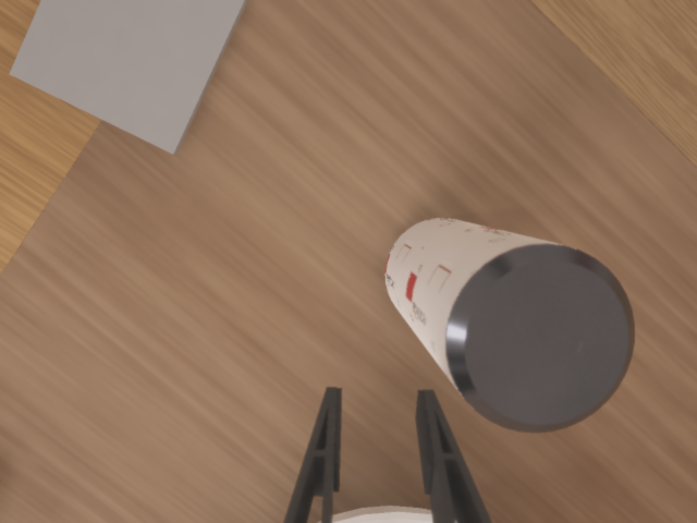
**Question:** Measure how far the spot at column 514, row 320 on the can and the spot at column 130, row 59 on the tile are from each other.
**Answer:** ~0.203 m

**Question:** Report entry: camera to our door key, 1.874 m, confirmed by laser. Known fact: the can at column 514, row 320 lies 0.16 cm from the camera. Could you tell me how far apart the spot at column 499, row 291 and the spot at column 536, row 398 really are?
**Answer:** ~0.031 m

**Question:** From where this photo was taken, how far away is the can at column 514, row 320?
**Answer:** I think there's been a mix-up: it looks like 0.161 m, not 0.16 cm.

